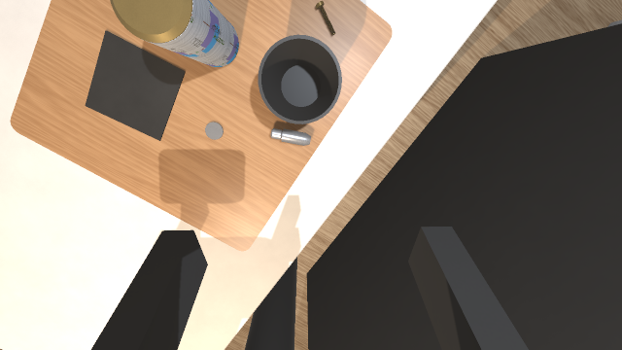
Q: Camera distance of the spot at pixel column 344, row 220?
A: 106.8 cm
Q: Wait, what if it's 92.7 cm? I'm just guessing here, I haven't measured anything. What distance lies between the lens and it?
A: 106.8 cm
